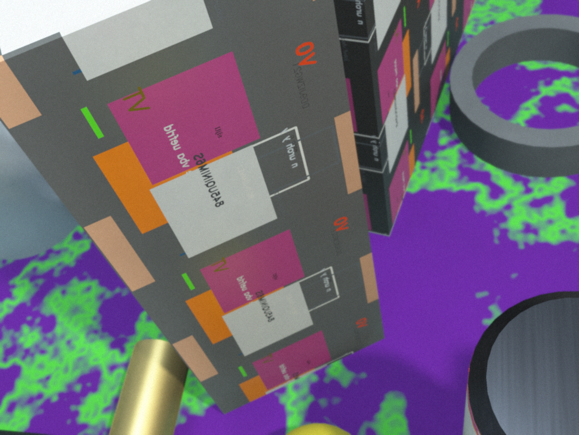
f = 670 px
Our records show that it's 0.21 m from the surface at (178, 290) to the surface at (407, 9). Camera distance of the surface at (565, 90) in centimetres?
51.6
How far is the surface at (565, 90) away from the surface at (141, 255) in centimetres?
38.2
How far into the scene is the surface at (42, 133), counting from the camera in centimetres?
21.2
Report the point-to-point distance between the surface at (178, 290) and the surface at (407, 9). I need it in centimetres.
21
